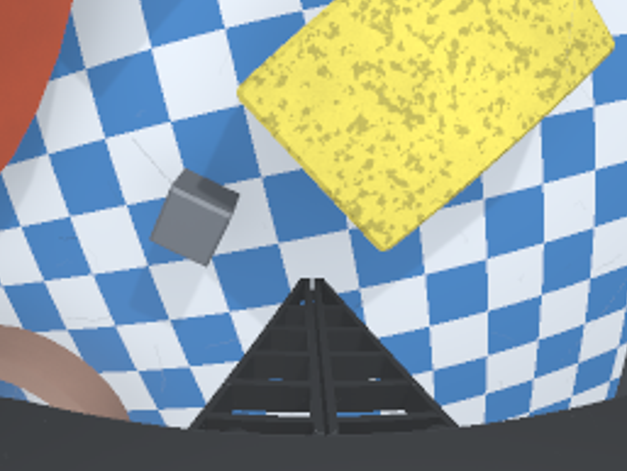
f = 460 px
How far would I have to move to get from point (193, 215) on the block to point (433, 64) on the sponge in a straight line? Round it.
9cm
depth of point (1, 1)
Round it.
12cm
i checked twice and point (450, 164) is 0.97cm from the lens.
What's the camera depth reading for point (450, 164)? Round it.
0.97cm can't be right. It looks like about 13cm.
